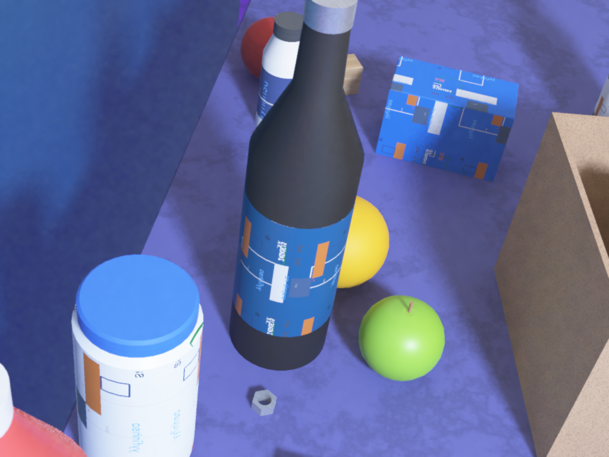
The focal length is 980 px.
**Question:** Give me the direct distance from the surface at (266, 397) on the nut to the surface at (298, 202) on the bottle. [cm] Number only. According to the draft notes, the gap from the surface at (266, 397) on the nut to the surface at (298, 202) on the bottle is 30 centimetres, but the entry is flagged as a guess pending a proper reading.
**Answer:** 17.2

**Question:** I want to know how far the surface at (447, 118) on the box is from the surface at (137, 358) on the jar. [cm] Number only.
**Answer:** 44.2

